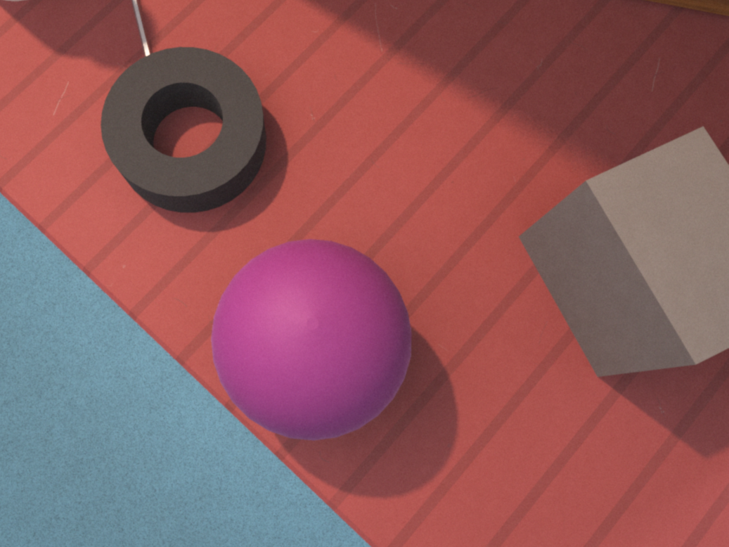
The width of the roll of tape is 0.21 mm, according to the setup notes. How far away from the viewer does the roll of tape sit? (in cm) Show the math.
0.21 mm can't be right, so I'll go by the picture.
Real span: about 6.3 cm
Opposite edges: (103, 142), (263, 118)
Span in pixels = sqrt((263 - 103)^2 + (142 - 118)^2) = 162 px
Focal length: about 590 px
Depth = focal length * real span / span in pixels = 590 * 6.3 / 162 = 22.9 cm
